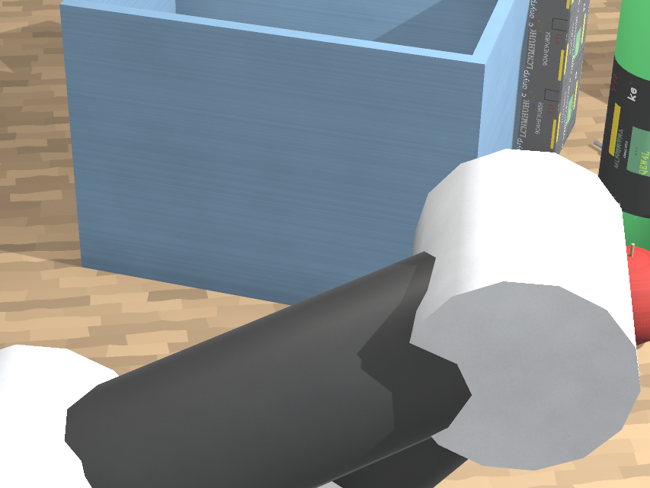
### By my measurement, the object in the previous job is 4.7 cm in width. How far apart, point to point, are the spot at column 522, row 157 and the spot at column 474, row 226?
6.2 cm

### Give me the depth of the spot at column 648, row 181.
115.8 cm

